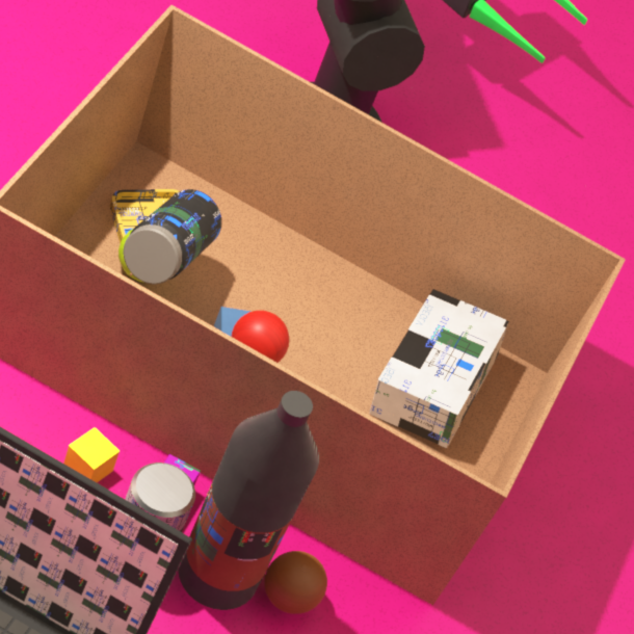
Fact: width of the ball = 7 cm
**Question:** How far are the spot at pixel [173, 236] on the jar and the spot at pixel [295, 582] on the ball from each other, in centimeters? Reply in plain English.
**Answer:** 43 cm

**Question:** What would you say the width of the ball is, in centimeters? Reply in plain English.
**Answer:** 7 cm wide.

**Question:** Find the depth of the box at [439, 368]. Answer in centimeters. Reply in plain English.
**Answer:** That's 213 cm.

